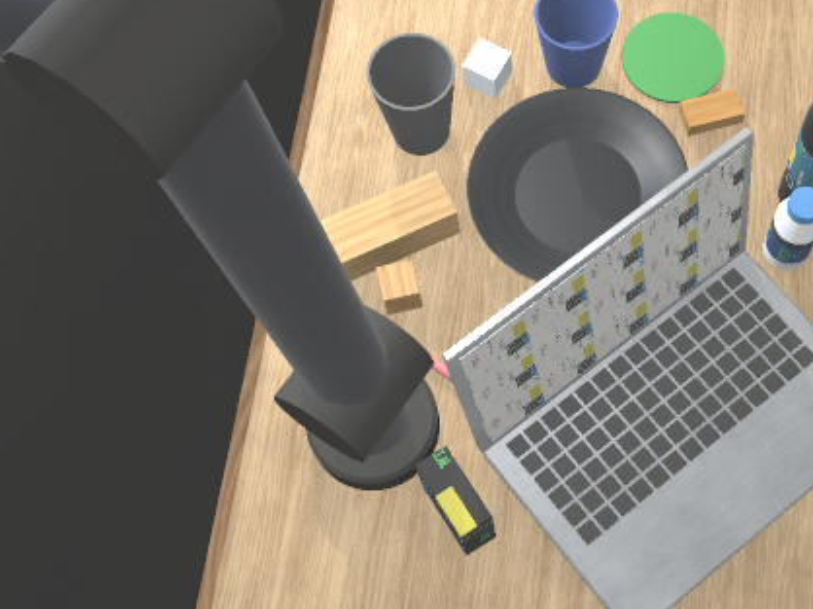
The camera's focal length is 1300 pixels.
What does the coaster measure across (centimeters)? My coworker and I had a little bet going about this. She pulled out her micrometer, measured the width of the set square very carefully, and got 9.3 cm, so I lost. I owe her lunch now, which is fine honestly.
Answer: It's about 9.7 cm across.
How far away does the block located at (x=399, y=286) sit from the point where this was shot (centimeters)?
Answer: Roughly 114.2 cm.
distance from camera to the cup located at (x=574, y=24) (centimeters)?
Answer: It's about 124.9 cm away.
